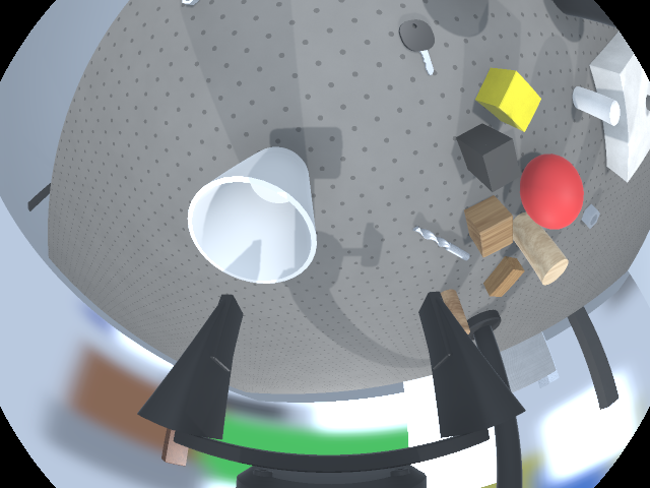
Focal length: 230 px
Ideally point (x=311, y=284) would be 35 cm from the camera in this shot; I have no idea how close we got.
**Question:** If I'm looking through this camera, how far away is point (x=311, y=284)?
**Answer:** I'd say 28.2 cm.

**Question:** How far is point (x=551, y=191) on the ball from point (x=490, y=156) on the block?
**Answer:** Around 7.5 cm.

